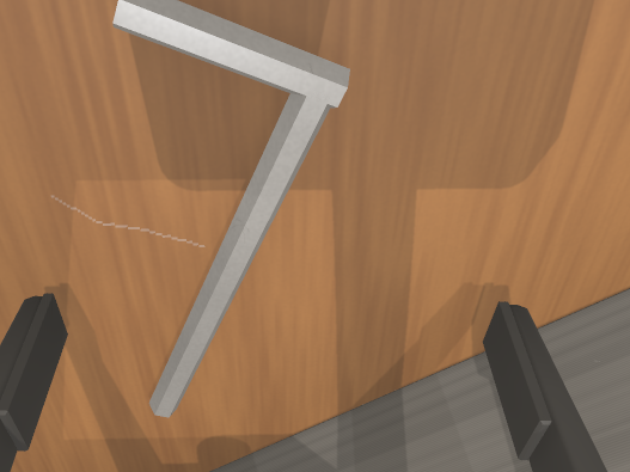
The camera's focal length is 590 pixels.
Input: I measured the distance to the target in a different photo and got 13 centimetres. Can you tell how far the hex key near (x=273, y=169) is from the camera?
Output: Around 9 centimetres.
